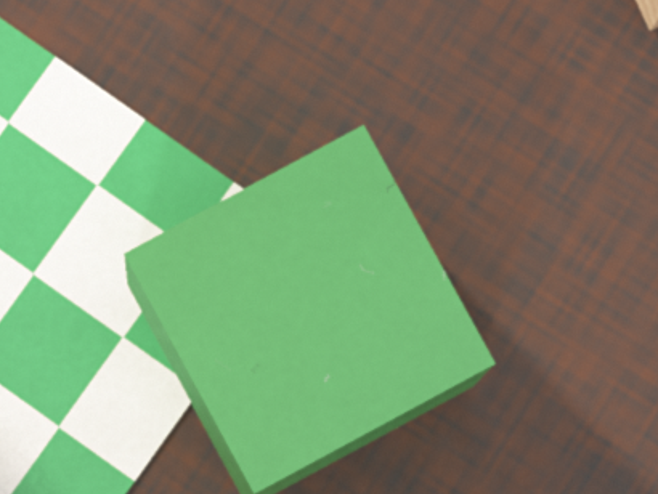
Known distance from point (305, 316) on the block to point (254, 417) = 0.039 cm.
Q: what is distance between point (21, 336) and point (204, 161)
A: Around 4.1 cm
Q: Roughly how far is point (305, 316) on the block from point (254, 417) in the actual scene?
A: I think there's been a mix-up: it looks like 1.7 cm, not 0.039 cm.
